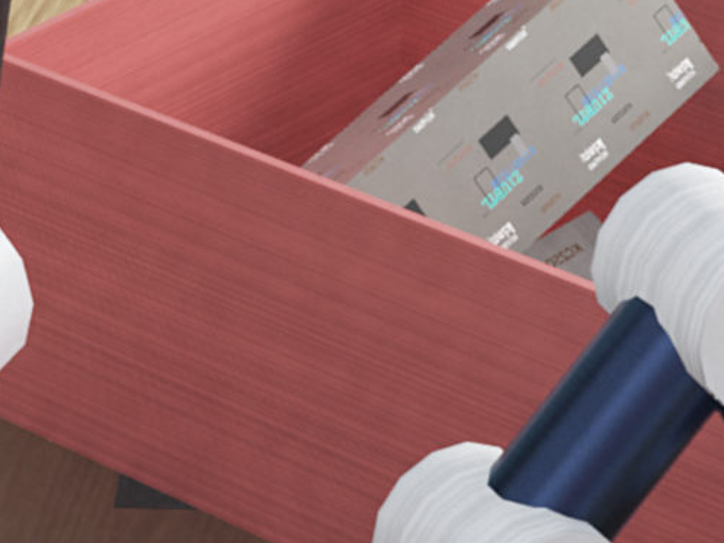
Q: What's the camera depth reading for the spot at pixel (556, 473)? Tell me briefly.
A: 144 cm or so.
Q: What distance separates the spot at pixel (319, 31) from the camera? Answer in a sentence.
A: The camera is 199 cm from the spot at pixel (319, 31).
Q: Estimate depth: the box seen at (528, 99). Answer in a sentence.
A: Its depth is about 180 cm.
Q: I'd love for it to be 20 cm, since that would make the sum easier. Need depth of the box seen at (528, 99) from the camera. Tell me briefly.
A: About 180 cm from the camera.
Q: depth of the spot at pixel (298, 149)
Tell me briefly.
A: About 200 cm from the camera.
